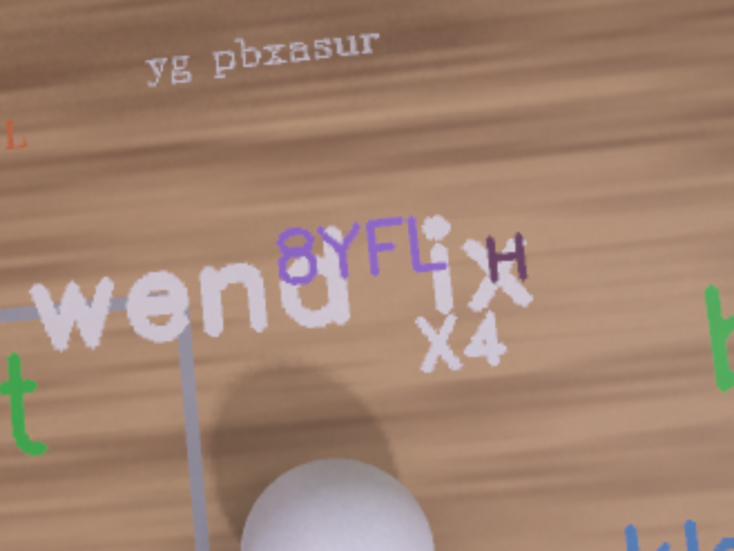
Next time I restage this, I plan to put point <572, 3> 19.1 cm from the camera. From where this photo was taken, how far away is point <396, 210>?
That's 22.6 cm.
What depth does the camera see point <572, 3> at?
Close to 23.3 cm.
